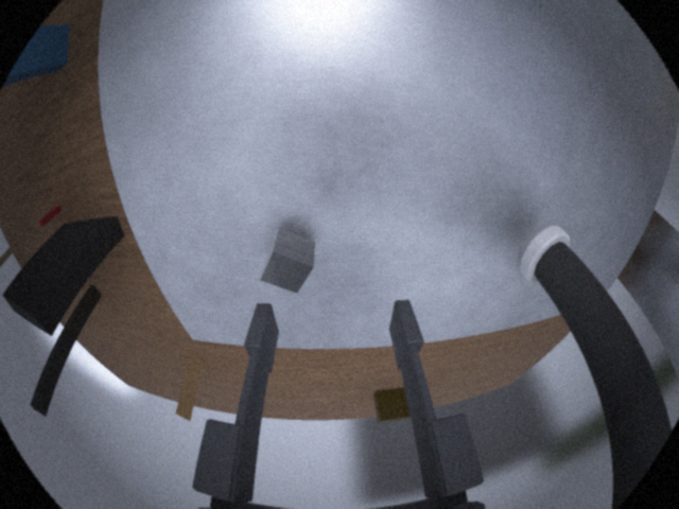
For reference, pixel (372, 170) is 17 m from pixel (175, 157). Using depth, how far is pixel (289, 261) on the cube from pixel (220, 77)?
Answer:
~15 centimetres
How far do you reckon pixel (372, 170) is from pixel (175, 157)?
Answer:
Roughly 17 centimetres. The 17 m figure must have the wrong number or unit.
